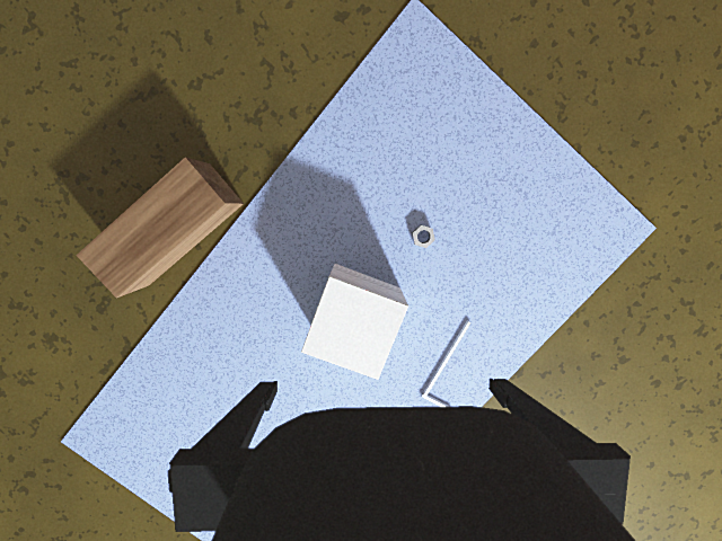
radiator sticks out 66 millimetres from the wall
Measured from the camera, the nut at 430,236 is 242 millimetres away.
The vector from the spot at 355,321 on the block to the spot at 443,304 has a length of 73 millimetres.
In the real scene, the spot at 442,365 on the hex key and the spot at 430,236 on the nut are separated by 88 millimetres, point to point.
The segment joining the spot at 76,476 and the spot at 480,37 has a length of 400 millimetres.
